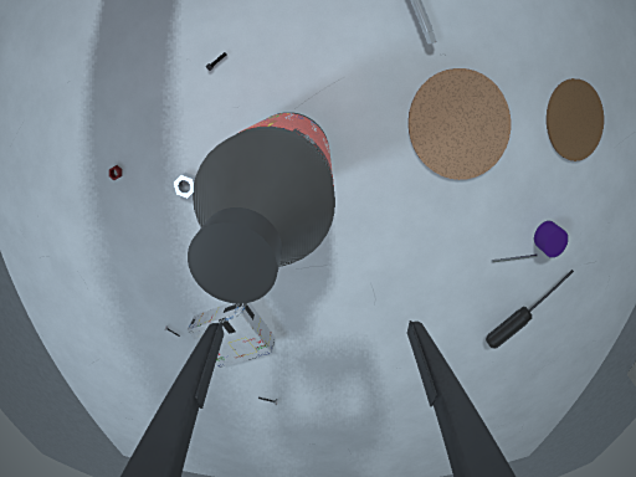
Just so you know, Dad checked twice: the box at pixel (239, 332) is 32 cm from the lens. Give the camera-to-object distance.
32 cm

